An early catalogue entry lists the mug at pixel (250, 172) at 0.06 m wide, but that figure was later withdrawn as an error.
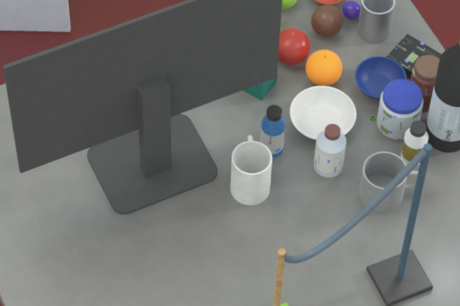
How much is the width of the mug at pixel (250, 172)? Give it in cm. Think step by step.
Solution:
Depth ≈ 301.2 cm
Endpoints: (231, 169), (271, 170)
Size in the image = √((271 - 231)² + (170 - 169)²) = 40 px
Focal length ≈ 1610 px
Physical size = depth · size in the image / focal length = 301.2 · 40 / 1610 = 7.5 cm
